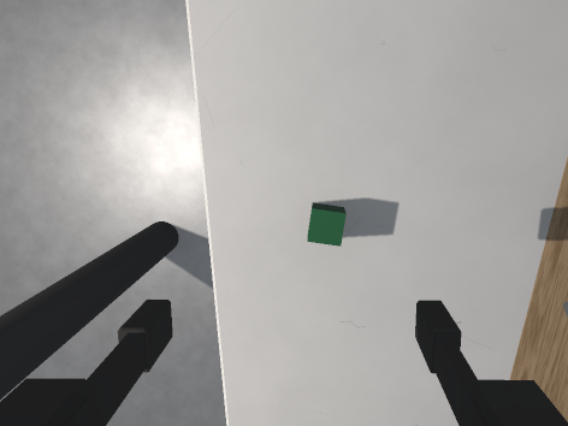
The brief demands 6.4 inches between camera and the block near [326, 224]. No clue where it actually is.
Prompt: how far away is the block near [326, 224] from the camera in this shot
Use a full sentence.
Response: Measured from the camera, the block near [326, 224] is 9.7 inches away.

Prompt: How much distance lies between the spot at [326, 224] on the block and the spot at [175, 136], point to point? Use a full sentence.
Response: From the spot at [326, 224] on the block to the spot at [175, 136] it is 39.8 inches.

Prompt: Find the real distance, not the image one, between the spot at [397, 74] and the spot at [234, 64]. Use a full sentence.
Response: A straight line from the spot at [397, 74] to the spot at [234, 64] would be 3.7 inches long.

